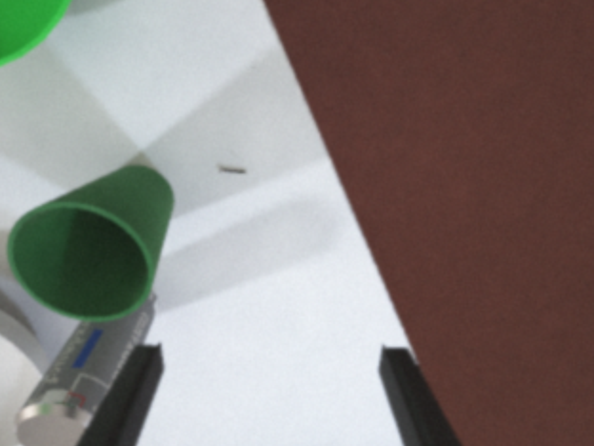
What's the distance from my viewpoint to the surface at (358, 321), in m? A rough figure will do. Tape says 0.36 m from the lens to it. 0.36
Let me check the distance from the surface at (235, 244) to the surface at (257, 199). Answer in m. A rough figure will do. 0.05
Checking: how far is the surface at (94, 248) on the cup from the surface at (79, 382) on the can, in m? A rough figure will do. 0.09
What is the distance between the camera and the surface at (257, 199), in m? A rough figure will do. 0.29
